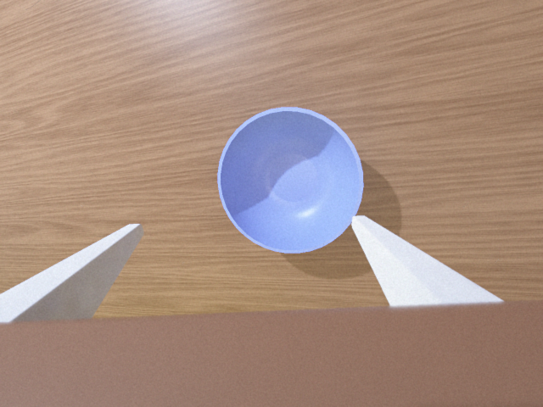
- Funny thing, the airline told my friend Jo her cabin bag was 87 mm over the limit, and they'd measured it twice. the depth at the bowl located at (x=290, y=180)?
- 243 mm.
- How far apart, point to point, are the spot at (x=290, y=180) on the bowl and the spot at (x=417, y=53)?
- 149 mm.
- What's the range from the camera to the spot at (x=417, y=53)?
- 193 mm.
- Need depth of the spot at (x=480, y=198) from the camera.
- 208 mm.
